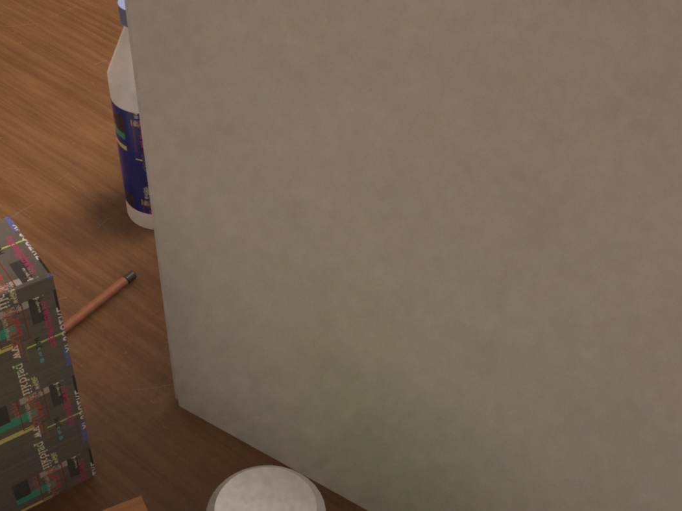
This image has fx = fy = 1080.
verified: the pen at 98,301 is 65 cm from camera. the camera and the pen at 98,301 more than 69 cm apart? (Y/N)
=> N.
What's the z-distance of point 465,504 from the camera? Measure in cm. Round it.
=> 50 cm.
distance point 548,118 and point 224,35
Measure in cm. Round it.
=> 13 cm.
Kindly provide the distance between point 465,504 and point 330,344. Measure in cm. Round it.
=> 10 cm.
